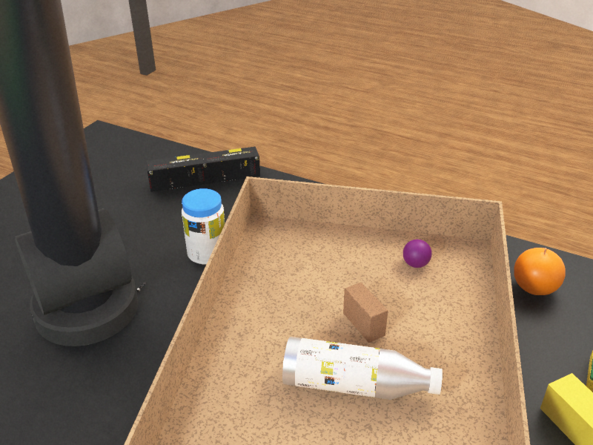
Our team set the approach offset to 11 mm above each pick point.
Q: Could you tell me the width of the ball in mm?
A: 42
